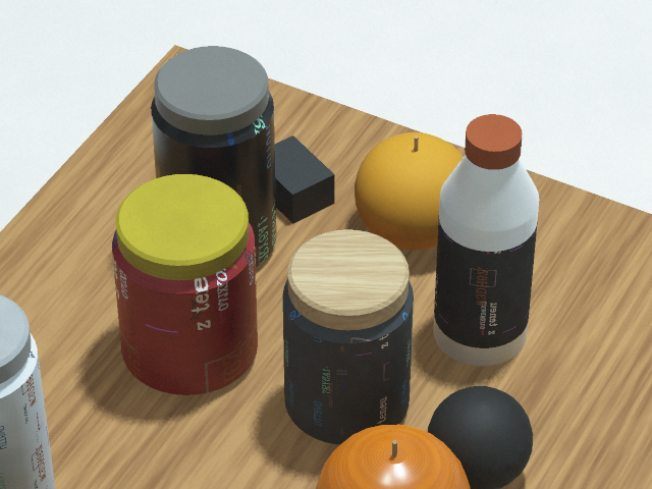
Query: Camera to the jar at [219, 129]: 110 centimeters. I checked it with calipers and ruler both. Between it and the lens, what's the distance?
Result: 110 centimeters
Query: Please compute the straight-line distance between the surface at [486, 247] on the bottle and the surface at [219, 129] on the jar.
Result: 14.3 centimeters
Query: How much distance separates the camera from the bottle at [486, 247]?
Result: 107.2 centimeters
